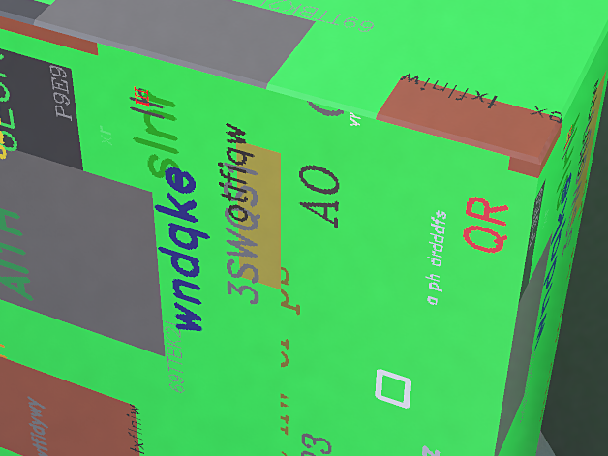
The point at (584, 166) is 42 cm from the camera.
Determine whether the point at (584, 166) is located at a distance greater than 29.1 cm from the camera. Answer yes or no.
Yes.
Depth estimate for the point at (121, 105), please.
38.9 cm.
